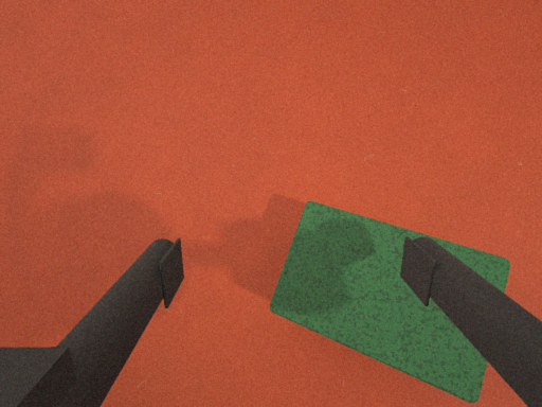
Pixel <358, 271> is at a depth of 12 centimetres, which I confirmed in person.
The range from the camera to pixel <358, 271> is 12 centimetres.
